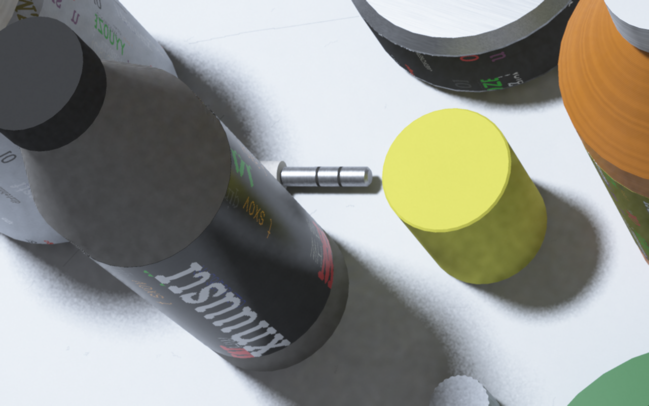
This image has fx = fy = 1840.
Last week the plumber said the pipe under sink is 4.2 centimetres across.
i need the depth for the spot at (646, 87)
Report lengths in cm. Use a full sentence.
The distance between the lens and the spot at (646, 87) is 43.4 centimetres.

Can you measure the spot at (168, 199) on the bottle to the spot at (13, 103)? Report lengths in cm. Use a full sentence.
The Euclidean distance from the spot at (168, 199) on the bottle to the spot at (13, 103) measures 5.1 centimetres.

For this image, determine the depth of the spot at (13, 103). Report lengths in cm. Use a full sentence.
The scene depth at the spot at (13, 103) is 43.9 centimetres.

